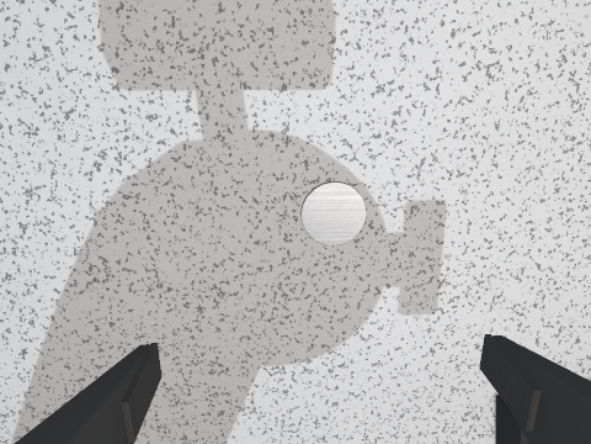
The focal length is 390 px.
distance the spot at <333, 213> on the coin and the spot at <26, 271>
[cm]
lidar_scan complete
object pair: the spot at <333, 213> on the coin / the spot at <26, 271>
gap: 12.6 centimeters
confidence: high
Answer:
12.6
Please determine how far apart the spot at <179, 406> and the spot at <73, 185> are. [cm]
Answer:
10.7
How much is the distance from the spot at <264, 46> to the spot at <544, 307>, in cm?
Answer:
16.2
